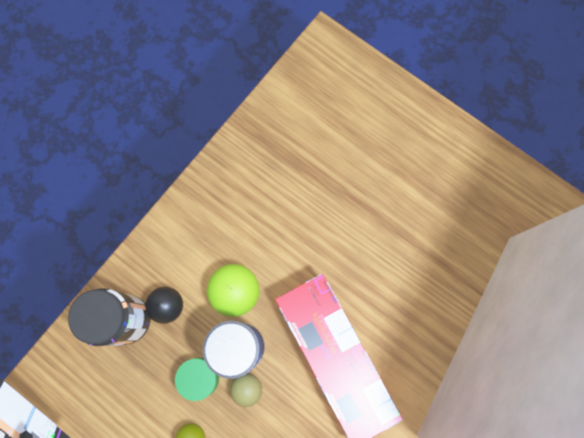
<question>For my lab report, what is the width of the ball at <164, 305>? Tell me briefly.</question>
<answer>Around 4.9 cm across.</answer>
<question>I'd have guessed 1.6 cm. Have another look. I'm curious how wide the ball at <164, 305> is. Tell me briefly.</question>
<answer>I'd put it at 4.9 cm.</answer>
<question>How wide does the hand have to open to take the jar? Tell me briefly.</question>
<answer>Close to 6.7 cm.</answer>
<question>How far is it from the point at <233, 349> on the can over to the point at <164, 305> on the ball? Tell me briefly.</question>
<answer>About 13.4 cm apart.</answer>
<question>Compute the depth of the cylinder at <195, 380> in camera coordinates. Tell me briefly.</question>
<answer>It's 71.2 cm away.</answer>
